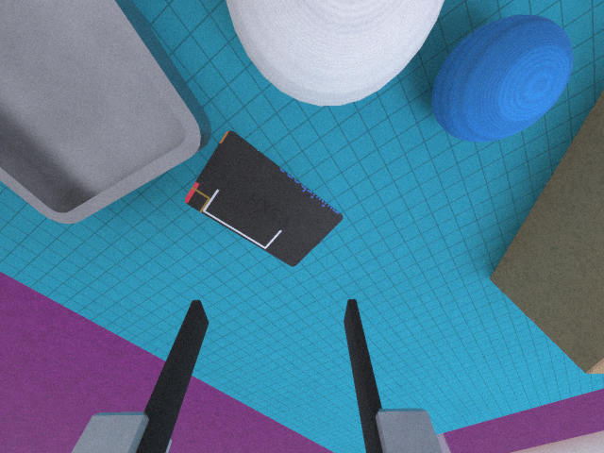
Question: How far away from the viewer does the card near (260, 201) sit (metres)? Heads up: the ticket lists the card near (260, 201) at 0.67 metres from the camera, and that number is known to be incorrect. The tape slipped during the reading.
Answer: 0.146 metres

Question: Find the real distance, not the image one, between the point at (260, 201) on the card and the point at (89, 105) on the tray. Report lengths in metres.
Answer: 0.094 metres

